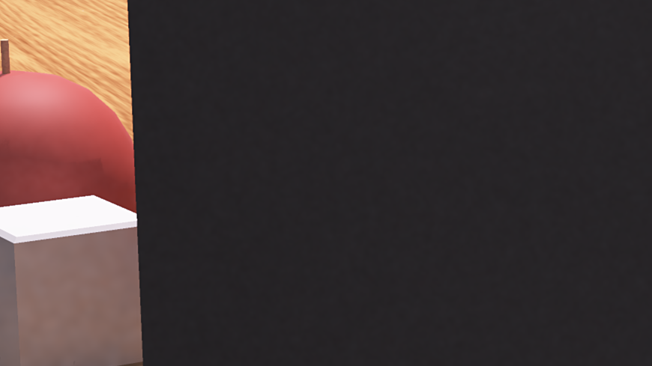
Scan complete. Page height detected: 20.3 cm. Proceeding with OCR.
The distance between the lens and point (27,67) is 121.2 cm.
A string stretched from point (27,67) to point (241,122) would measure 88.2 cm.
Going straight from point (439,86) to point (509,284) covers 2.9 cm.
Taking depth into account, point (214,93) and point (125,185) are 36.1 cm apart.
